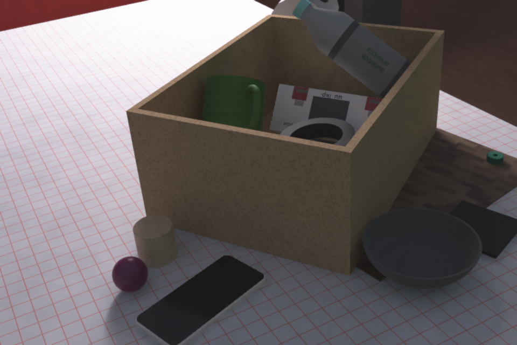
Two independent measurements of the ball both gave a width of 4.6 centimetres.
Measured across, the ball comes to 4.6 centimetres.
